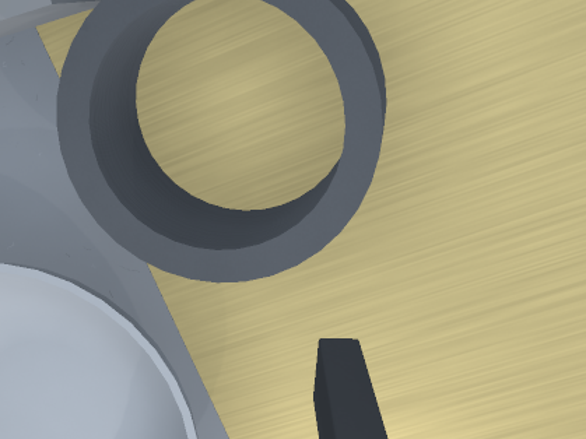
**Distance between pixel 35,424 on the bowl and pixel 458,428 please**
15.9 cm

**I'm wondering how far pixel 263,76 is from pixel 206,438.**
13.8 cm

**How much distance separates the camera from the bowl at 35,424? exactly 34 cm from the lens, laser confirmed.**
34 cm

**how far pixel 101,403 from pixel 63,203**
7.8 cm

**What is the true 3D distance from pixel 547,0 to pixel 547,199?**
6.3 cm

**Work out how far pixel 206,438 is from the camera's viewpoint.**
33.6 cm

